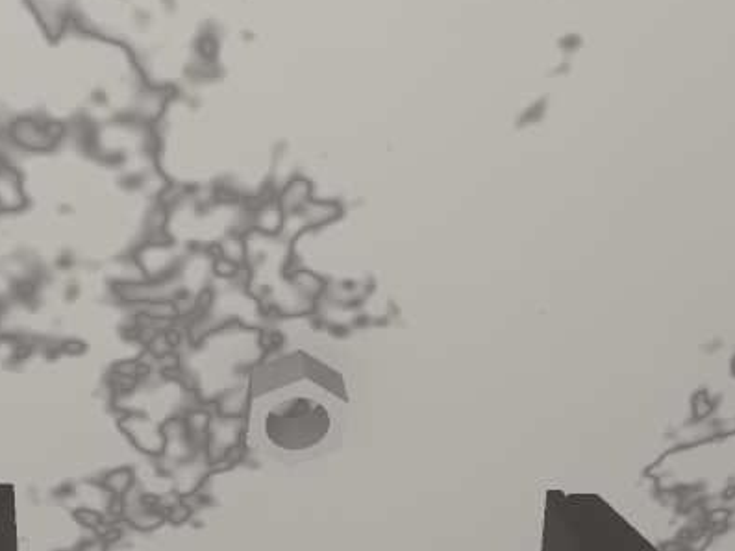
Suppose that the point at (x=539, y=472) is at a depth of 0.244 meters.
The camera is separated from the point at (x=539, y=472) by 0.244 meters.
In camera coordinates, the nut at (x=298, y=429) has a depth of 0.214 meters.
